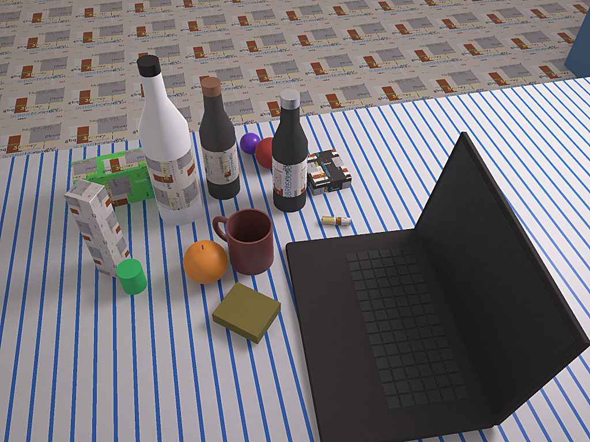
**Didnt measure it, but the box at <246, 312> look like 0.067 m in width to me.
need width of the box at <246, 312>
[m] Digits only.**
0.083

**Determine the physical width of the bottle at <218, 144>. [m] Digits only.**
0.058

